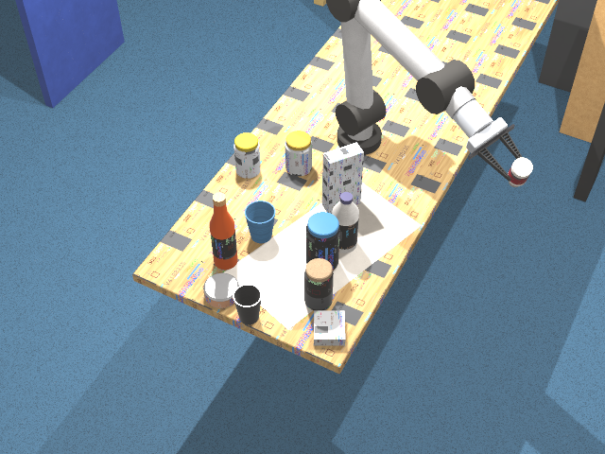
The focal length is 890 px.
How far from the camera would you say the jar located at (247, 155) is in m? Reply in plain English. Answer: Estimated at 2.33 metres.
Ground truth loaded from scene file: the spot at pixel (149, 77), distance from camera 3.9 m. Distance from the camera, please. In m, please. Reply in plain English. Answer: 3.9 metres from the camera.
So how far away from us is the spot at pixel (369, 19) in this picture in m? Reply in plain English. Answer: The depth is 2.16 metres.
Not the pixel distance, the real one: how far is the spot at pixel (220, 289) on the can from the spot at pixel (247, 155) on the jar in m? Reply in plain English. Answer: I get 0.41 metres.
